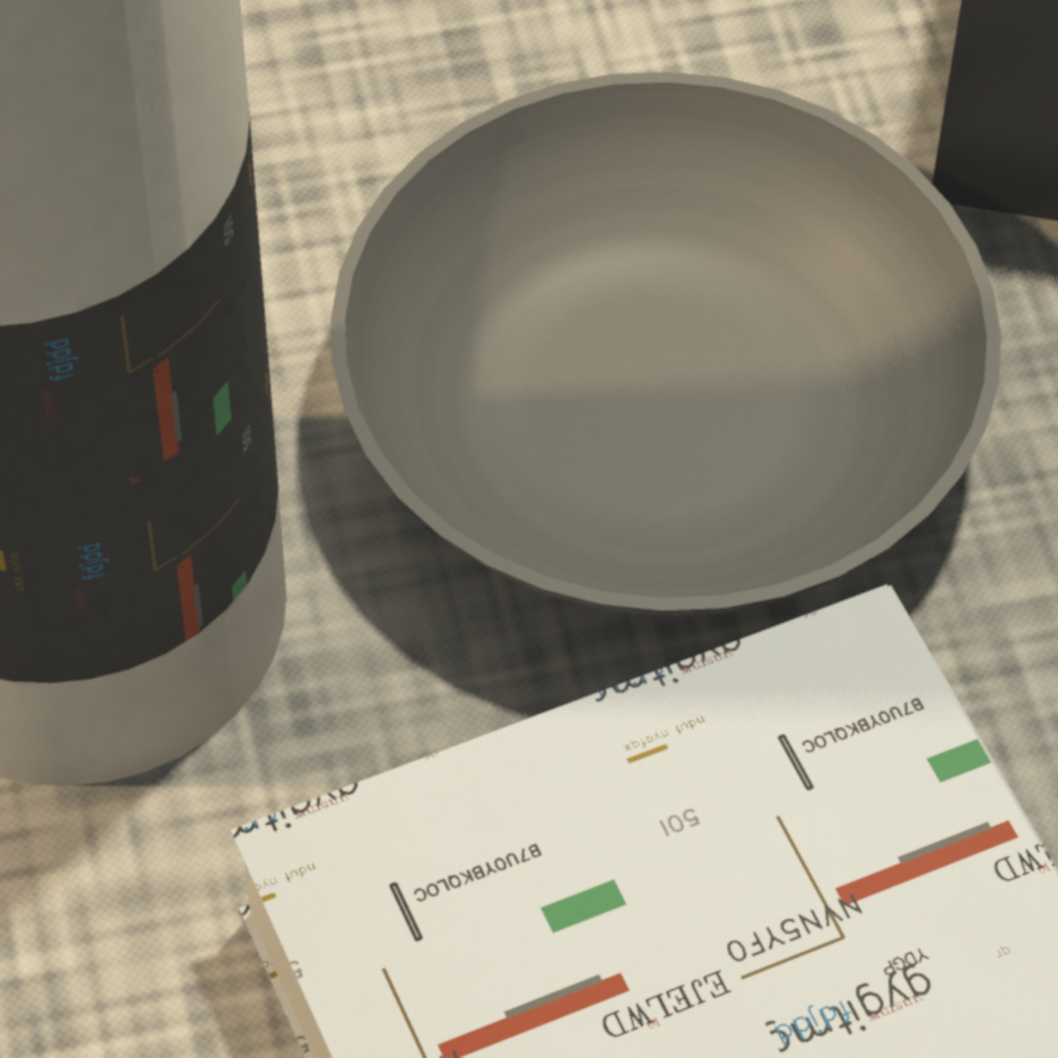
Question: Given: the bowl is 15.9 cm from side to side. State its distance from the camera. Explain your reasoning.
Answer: Real size ≈ 15.9 cm (your figure)
Opposite edges: (332, 312), (998, 375)
Size in pixels = √((998 − 332)² + (375 − 312)²) = 669 px
Focal length ≈ 3720 px
Distance = focal length × real size / size in pixels = 3720 × 15.9 / 669 = 88.4 cm
